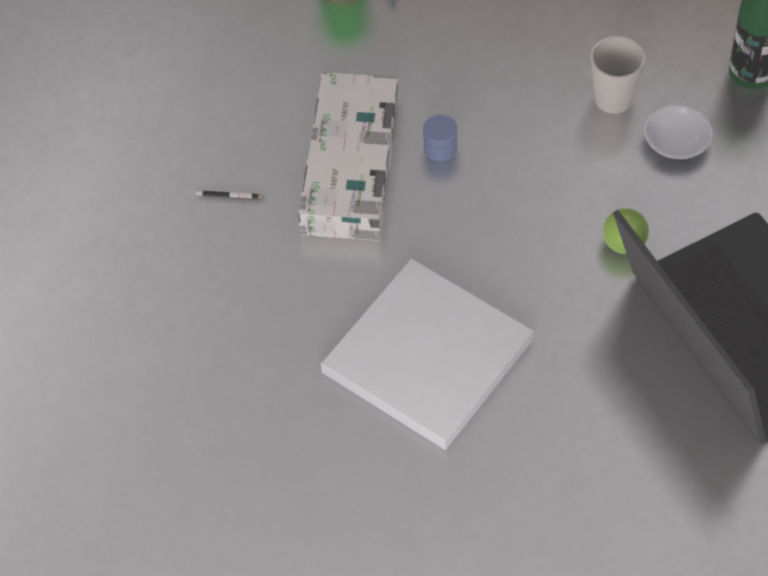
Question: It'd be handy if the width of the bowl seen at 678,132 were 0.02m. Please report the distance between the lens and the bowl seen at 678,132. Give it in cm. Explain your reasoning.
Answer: Physical size ≈ 9.5 cm
Opposite edges: (644, 132), (711, 132)
Size in the image = 711 - 644 = 67 px
Focal length ≈ 1870 px
Distance from the camera = focal length · physical size / size in the image = 1870 · 9.5 / 67 = 265.1 cm
